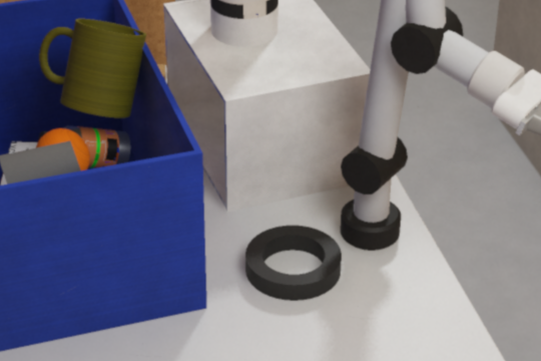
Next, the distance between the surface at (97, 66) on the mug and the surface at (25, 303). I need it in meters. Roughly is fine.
0.3

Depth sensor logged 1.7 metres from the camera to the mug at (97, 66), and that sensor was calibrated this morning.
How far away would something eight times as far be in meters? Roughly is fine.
13.6

